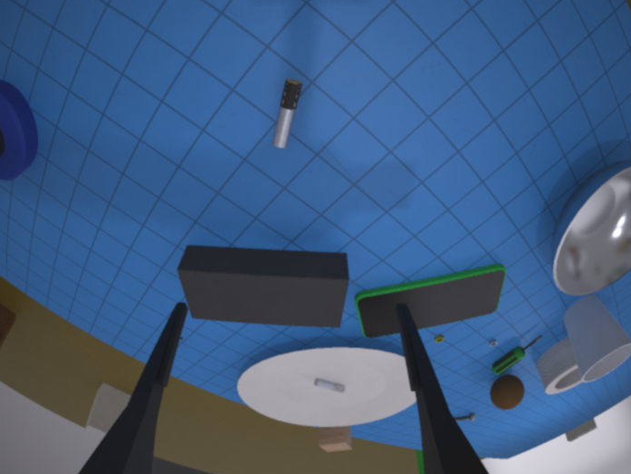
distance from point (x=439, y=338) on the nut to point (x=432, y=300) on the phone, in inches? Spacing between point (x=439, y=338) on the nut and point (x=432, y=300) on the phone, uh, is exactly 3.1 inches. 3.1 inches
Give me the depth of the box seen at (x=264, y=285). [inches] 10.3 inches
